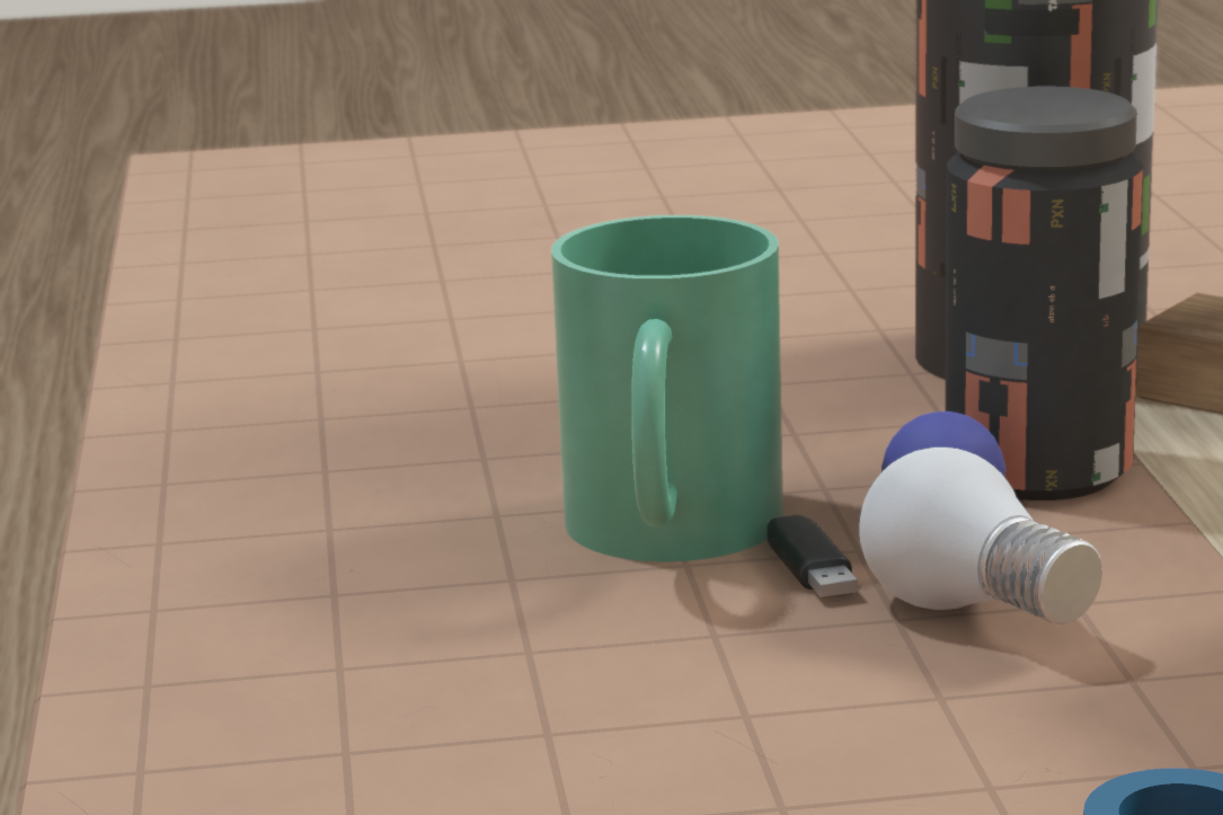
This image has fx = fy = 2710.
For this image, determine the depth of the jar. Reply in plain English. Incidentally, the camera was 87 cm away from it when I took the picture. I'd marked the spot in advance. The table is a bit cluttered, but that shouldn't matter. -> That's 87 cm.
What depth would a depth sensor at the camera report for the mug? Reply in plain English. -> That's 84 cm.
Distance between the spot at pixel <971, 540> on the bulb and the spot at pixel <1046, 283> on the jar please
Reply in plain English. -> 12 cm
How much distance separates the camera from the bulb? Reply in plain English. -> The depth is 79 cm.
